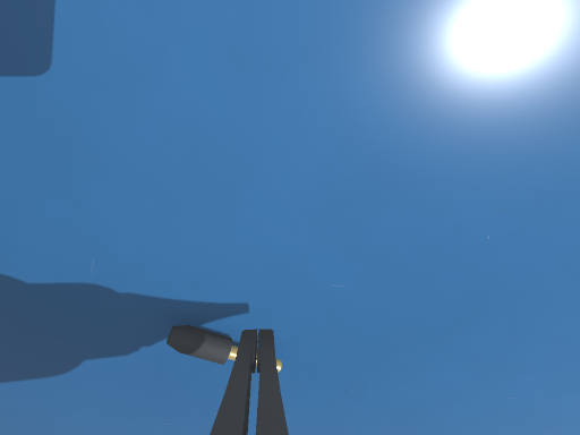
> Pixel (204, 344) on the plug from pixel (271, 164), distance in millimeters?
Approximately 92 millimeters
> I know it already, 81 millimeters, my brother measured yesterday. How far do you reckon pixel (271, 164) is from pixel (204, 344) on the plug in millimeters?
81 millimeters
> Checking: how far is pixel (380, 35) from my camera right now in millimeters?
Approximately 76 millimeters
